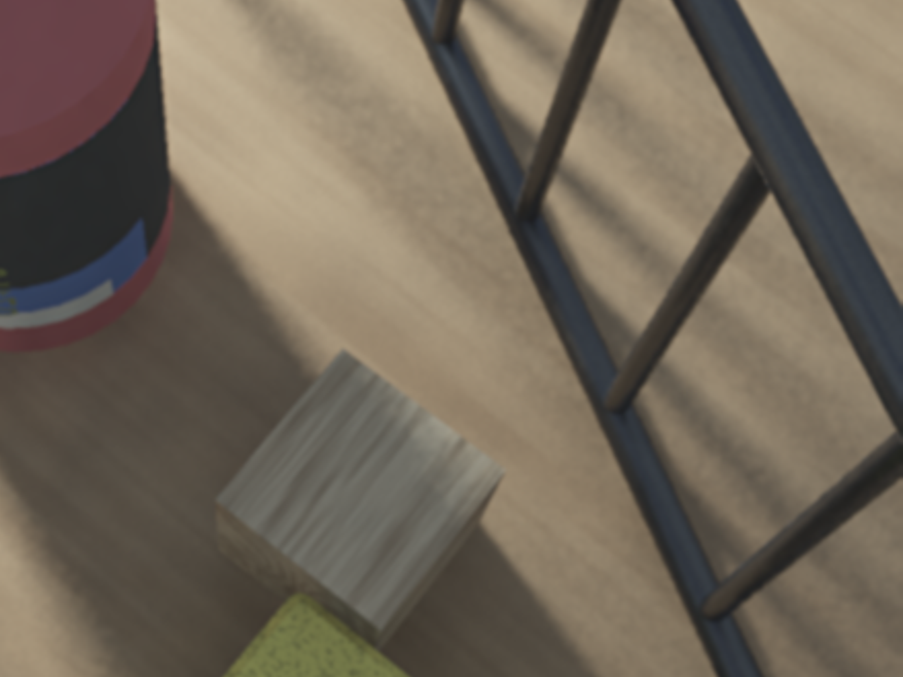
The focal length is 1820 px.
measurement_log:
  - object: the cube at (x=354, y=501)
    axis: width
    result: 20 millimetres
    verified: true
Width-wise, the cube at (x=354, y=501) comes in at 20 millimetres.
